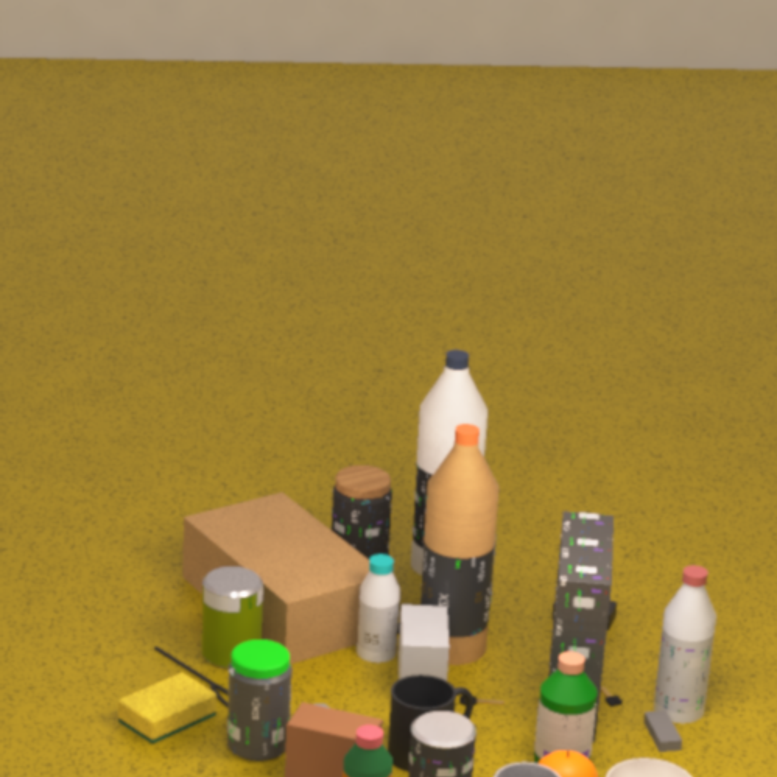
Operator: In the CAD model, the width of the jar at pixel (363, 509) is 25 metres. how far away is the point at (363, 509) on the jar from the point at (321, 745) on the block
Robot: ~0.49 metres
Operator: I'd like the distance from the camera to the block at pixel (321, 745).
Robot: ~3.09 metres
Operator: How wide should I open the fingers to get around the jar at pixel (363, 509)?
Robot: I think there's been a mix-up: it looks like 0.08 metres, not 25 metres.
